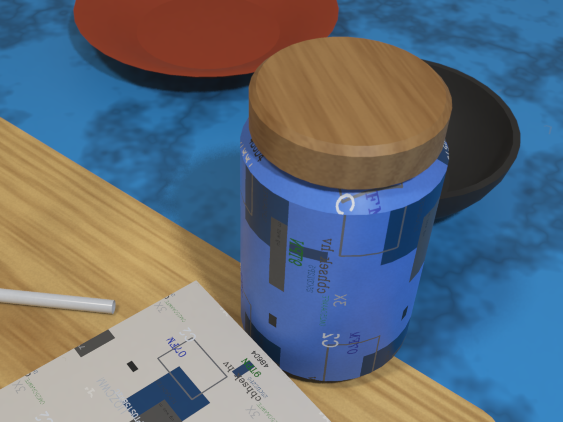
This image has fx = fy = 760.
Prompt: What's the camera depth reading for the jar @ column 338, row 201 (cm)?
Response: The jar @ column 338, row 201 sits about 20.2cm away.

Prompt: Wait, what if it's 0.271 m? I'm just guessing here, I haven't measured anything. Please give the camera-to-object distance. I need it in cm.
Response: Depth: 20.2cm.

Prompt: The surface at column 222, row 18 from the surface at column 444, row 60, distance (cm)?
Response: Somewhere around 12.7cm.

